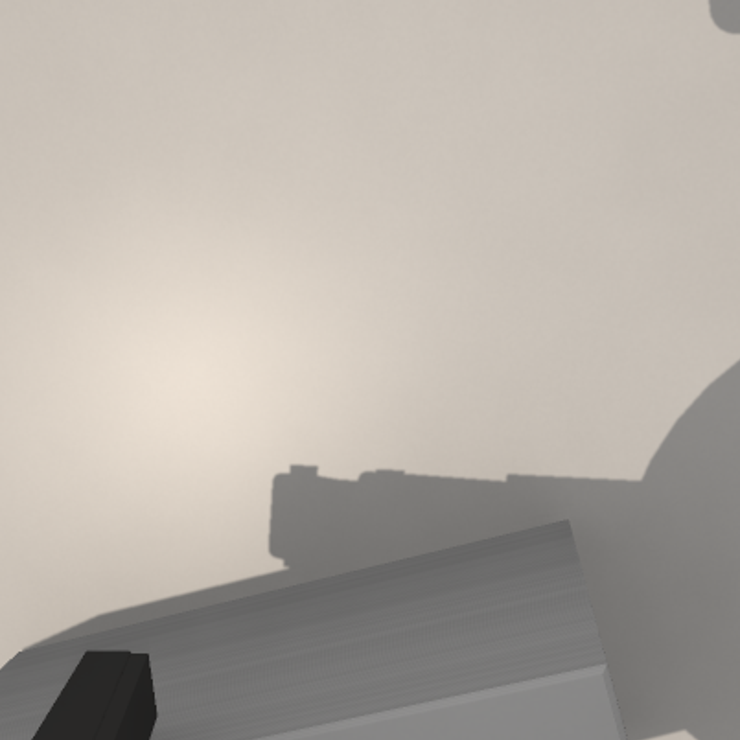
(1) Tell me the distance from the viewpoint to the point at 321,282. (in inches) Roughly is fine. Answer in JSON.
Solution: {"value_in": 6}
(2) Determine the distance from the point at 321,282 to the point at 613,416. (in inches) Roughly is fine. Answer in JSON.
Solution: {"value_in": 2}
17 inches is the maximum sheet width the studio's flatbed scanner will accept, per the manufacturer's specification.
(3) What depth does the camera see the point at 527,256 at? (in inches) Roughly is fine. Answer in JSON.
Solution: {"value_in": 6}
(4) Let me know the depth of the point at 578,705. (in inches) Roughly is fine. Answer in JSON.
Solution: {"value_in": 4}
